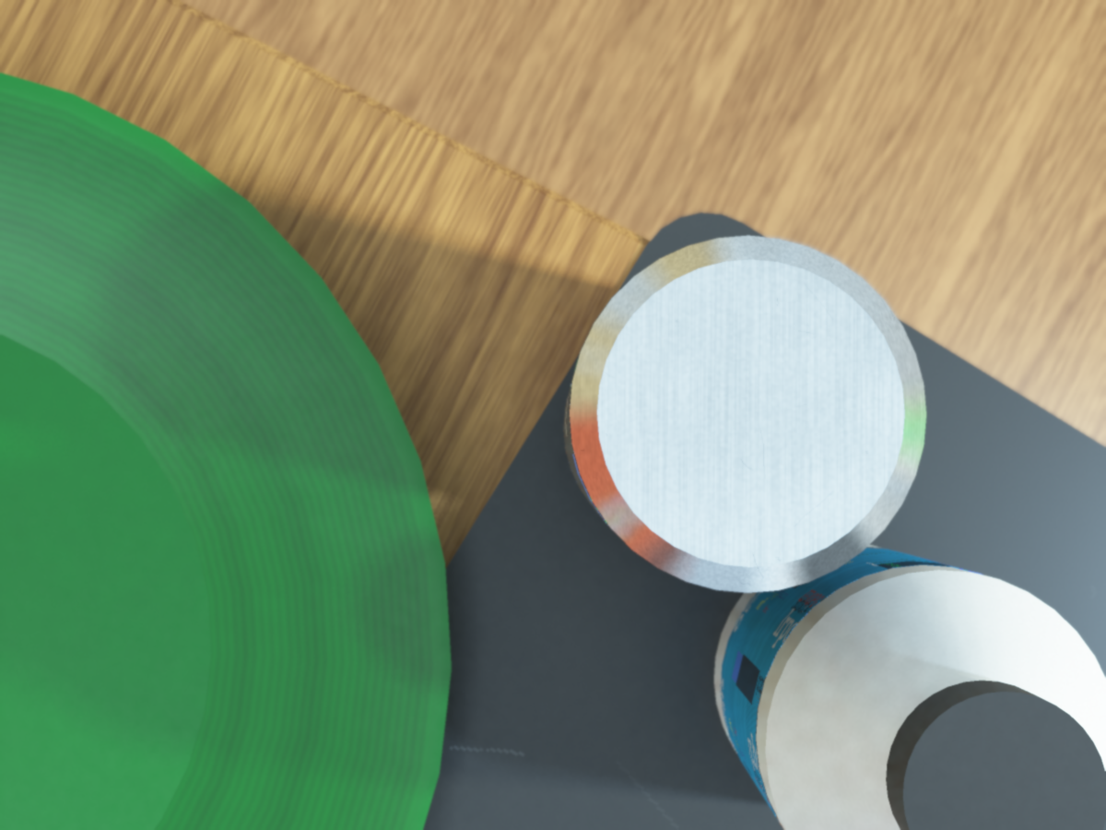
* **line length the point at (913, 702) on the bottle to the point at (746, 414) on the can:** 5.5 centimetres
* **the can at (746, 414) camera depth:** 25.3 centimetres
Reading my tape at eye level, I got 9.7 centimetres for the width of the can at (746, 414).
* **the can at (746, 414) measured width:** 9.7 centimetres
